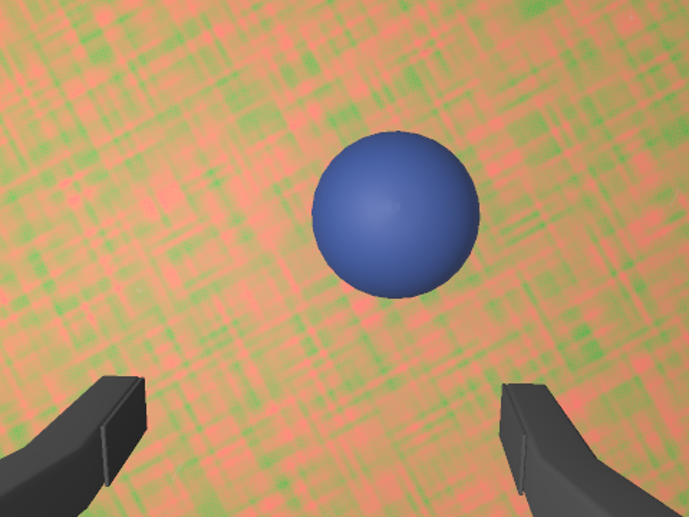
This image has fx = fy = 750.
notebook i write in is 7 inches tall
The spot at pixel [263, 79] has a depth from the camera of 13 inches.
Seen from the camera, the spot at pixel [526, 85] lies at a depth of 13 inches.
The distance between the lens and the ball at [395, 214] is 10 inches.
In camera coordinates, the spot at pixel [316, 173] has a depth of 13 inches.
